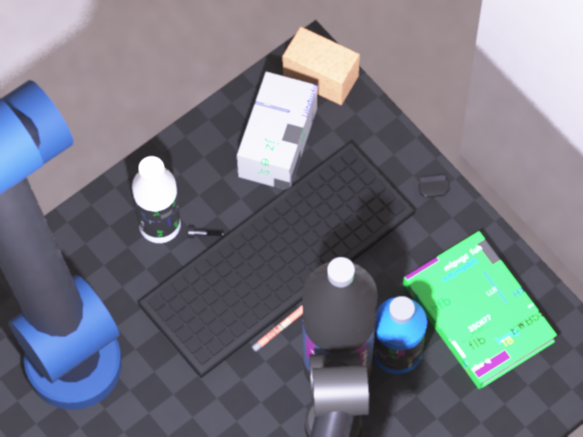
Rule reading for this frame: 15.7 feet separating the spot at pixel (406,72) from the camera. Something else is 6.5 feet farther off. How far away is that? Going by the figure you gave, it's 22.2 feet.
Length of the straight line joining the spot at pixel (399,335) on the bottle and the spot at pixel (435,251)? 0.8 feet
